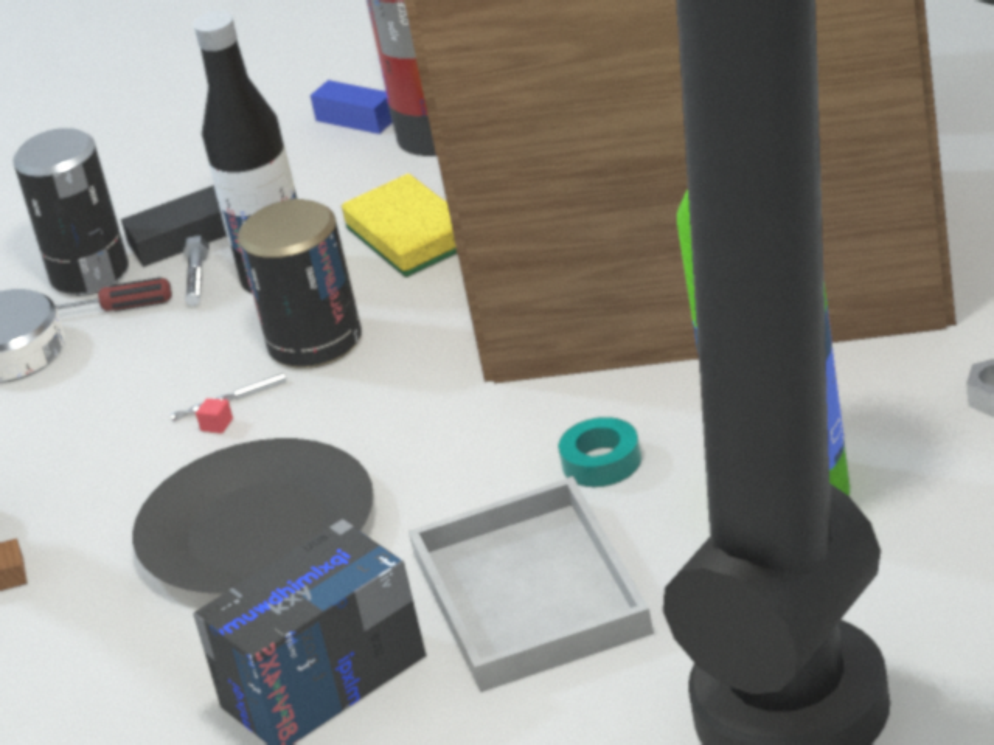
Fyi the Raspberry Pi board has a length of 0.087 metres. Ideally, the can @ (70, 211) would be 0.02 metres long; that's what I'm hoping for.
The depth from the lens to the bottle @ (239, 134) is 2.28 metres.
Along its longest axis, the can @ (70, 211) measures 0.13 metres.
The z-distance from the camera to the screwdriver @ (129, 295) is 2.37 metres.
